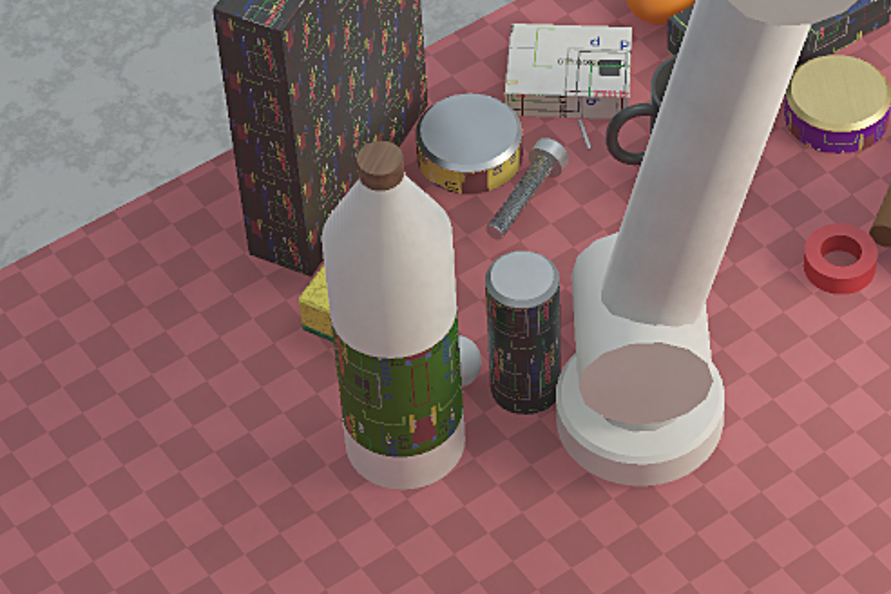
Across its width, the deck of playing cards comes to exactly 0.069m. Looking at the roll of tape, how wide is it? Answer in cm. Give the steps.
Distance from the camera ≈ 211.0 cm
Endpoints: (804, 258), (875, 258)
Apparent size = 875 − 804 = 71 px
Focal length ≈ 2740 px
Actual size = distance from the camera × apparent size ÷ focal length = 211.0 × 71 ÷ 2740 = 5.5 cm
